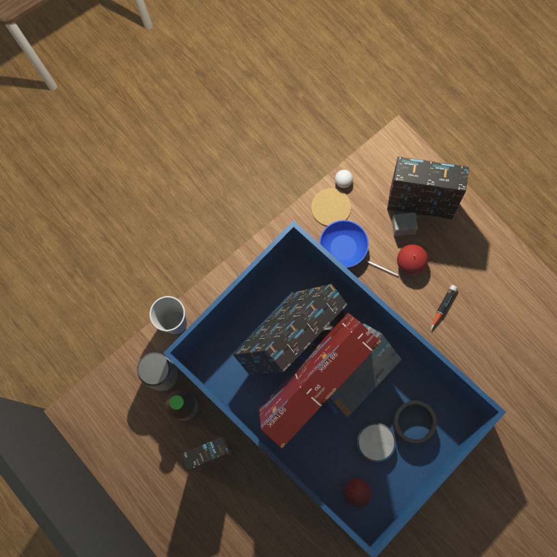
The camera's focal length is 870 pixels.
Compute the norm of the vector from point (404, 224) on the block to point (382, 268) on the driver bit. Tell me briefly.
Looks like 0.11 m.
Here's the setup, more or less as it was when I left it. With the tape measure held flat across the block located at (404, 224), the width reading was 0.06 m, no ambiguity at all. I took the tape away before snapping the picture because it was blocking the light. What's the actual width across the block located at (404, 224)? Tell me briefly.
0.06 m
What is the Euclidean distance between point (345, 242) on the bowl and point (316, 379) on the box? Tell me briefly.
It comes to 0.52 m.
